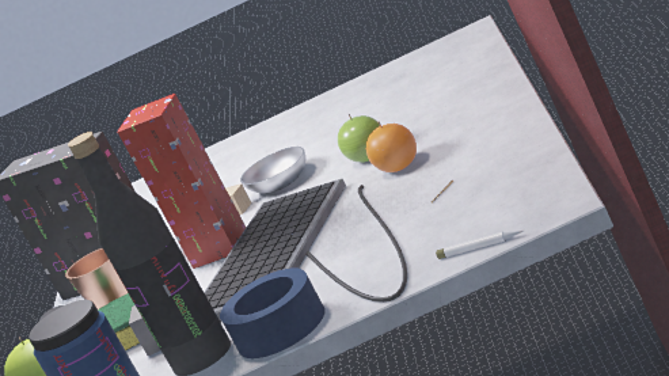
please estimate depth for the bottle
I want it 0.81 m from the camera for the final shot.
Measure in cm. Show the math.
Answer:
Physical span ~ 7.4 cm
Edge pixels: (114, 268), (171, 235)
Span in the image = sqrt((171 - 114)**2 + (268 - 235)**2) = 66 px
Focal length ~ 1670 px
Depth = focal length * physical span / span in the image = 1670 * 7.4 / 66 = 187.2 cm
